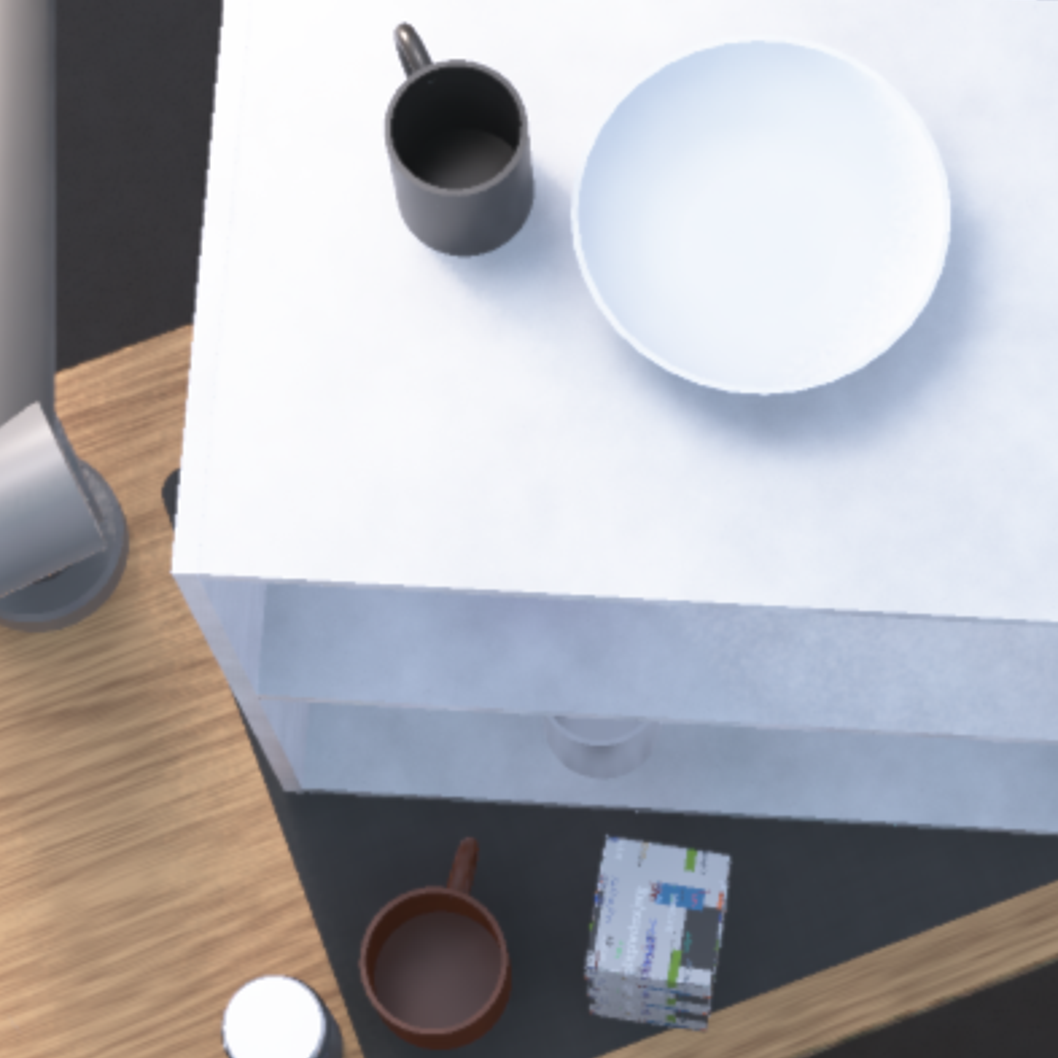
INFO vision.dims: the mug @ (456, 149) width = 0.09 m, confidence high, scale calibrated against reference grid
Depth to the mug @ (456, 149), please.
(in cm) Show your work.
Physical size = 9.0 cm (as stated)
Endpoints: (386, 138), (529, 138)
Size in the image = 529 - 386 = 143 px
Focal length ≈ 3820 px
Distance from the camera = focal length * physical size / size in the image = 3820 * 9.0 / 143 = 240.4 cm
